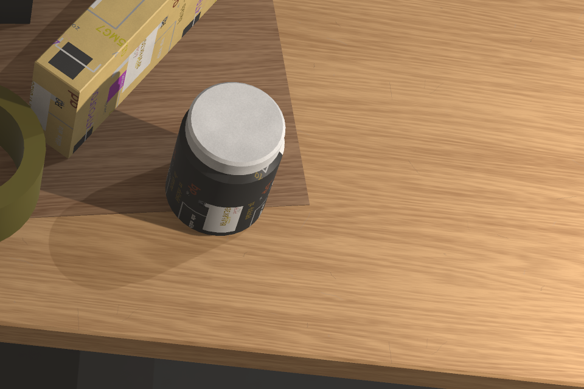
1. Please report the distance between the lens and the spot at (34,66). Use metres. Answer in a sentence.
Seen from the camera, the spot at (34,66) lies at a depth of 1.27 m.
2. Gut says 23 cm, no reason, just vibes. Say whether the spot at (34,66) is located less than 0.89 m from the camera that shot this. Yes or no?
No
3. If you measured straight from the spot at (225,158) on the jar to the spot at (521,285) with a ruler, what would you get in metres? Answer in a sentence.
The direct distance between the spot at (225,158) on the jar and the spot at (521,285) works out to 0.24 m.
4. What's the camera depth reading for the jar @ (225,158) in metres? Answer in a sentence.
The jar @ (225,158) sits 1.24 m from the camera.
